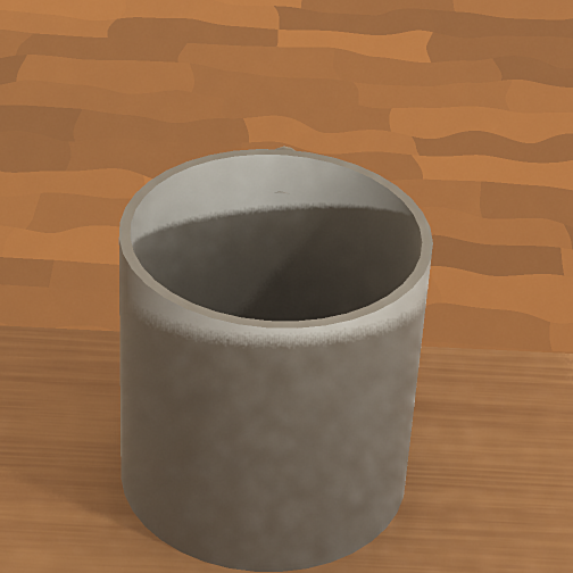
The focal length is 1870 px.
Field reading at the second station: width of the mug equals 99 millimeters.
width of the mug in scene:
99 millimeters.
